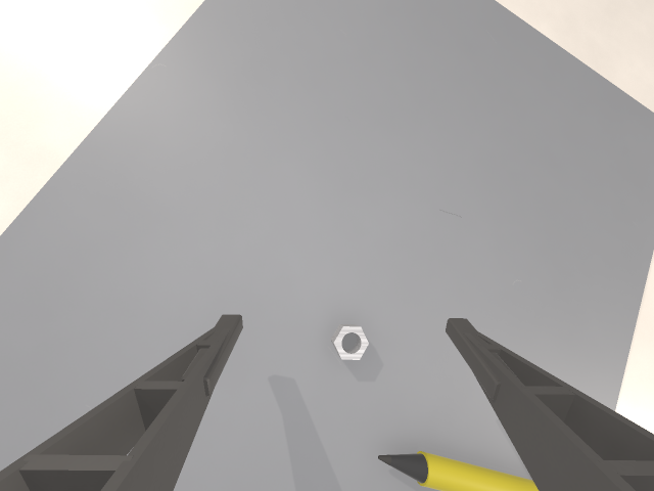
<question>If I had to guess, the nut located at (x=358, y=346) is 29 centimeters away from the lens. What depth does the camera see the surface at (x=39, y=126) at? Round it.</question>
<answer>about 13 centimeters</answer>
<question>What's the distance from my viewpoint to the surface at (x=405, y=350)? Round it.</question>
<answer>about 15 centimeters</answer>
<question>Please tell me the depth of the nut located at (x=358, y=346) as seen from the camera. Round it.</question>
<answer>about 14 centimeters</answer>
